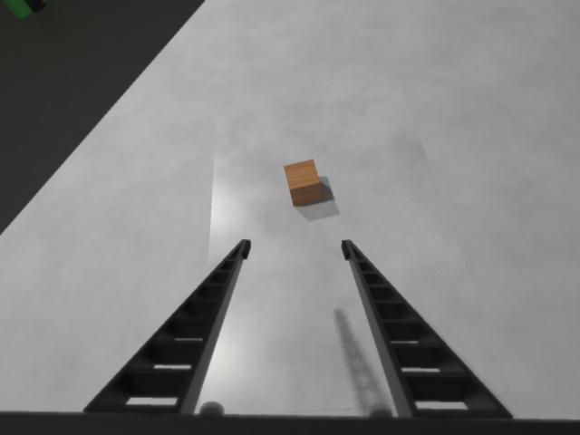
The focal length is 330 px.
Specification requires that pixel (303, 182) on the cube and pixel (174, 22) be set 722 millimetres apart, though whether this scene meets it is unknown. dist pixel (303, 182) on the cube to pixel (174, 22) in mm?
2365 millimetres
